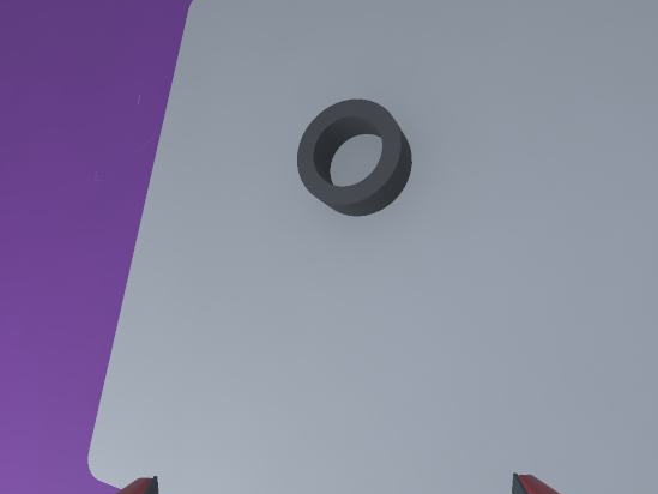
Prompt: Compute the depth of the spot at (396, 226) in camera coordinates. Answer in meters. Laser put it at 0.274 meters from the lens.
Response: 0.274 meters

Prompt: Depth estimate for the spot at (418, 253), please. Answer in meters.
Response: 0.265 meters

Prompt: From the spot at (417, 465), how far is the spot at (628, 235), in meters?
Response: 0.154 meters

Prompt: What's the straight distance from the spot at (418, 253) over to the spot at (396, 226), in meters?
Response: 0.021 meters

